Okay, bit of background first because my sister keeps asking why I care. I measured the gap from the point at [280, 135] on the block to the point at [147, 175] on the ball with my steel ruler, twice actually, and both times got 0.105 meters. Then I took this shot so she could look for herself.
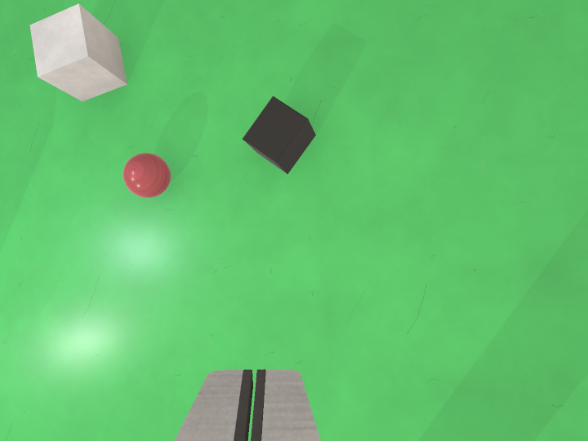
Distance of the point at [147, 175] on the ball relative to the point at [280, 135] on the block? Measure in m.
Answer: 0.105
